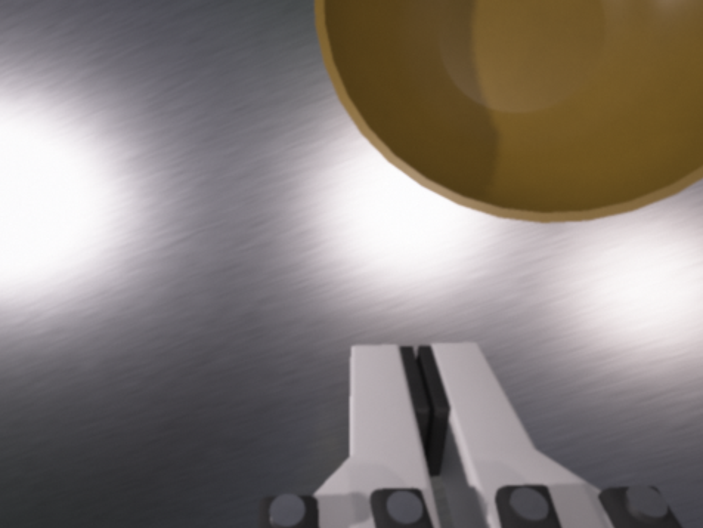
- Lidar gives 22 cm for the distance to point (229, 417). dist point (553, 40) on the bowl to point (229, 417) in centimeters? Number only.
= 19.4
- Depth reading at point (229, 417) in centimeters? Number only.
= 22
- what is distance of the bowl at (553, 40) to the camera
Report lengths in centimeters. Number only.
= 20.2
